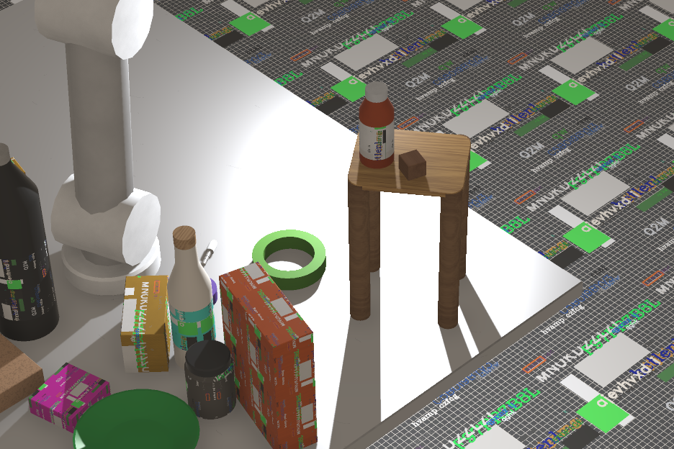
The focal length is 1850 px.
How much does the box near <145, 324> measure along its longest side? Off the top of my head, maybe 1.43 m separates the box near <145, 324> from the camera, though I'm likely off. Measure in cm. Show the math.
Distance from the camera ≈ 258.7 cm
Edges: (144, 275), (146, 371)
Size in the image = √((146 − 144)² + (371 − 275)²) = 96 px
True size = distance from the camera × size in the image / focal length = 258.7 × 96 / 1850 = 13.4 cm
